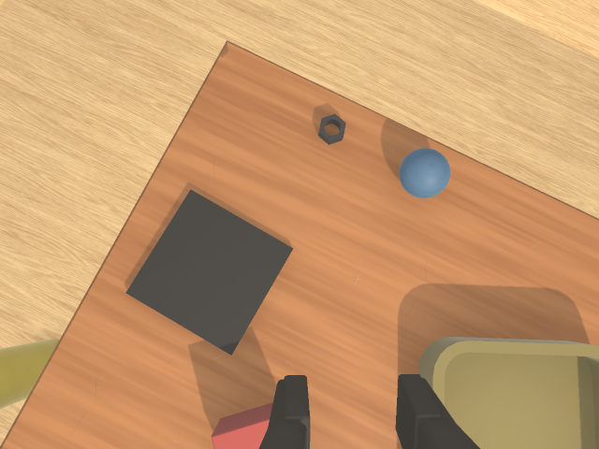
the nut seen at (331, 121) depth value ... 31 centimeters
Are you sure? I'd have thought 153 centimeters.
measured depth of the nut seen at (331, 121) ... 31 centimeters
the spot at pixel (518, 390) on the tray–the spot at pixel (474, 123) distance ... 84 centimeters
